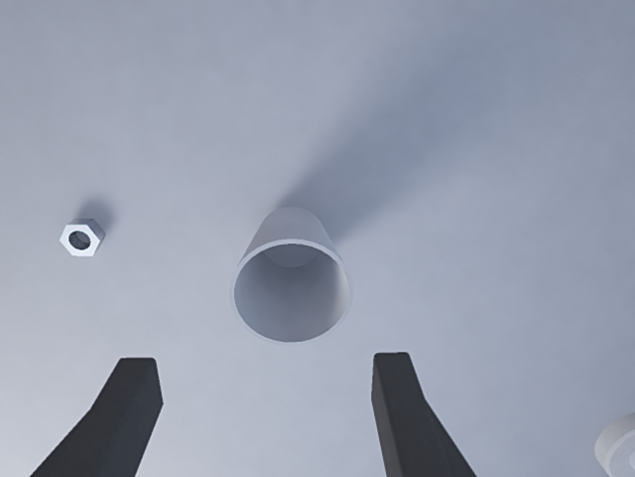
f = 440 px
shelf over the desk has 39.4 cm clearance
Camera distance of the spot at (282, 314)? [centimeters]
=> 31.8
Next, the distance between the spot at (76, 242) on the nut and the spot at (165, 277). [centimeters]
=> 7.2
